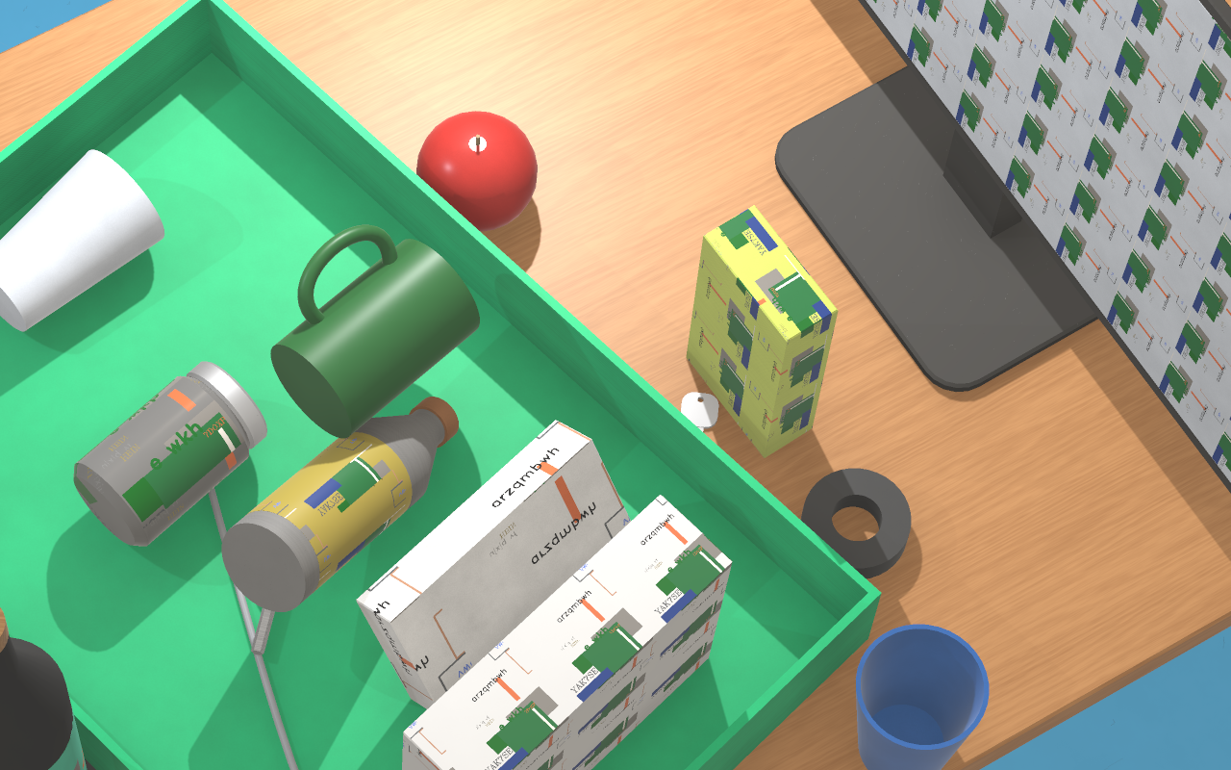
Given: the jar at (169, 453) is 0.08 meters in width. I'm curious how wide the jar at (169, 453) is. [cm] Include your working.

Real size = 8.0 cm (your figure)
There's nothing to calculate: the width is 8.0 cm.
